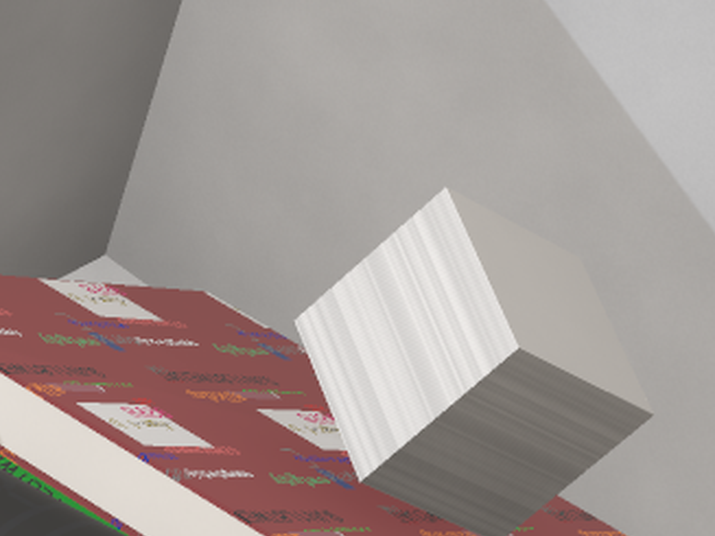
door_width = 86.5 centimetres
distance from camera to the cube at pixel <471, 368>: 69 centimetres.
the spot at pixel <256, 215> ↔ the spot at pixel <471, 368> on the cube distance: 23.8 centimetres.
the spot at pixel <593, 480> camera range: 89 centimetres.
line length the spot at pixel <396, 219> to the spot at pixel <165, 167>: 6.7 centimetres.
